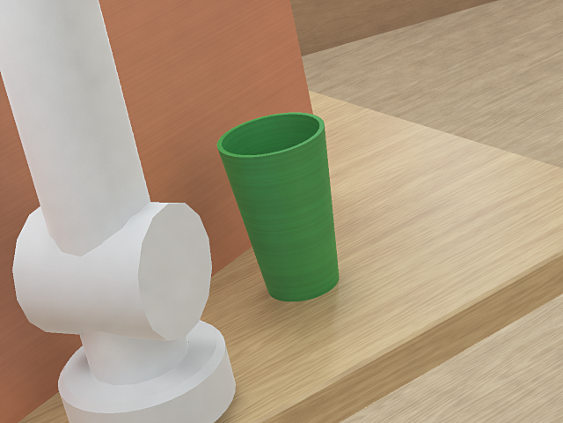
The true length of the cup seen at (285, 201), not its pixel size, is 0.119 m.
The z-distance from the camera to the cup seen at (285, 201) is 0.762 m.
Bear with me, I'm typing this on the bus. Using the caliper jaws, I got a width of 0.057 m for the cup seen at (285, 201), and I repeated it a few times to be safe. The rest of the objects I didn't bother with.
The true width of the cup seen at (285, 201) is 0.057 m.
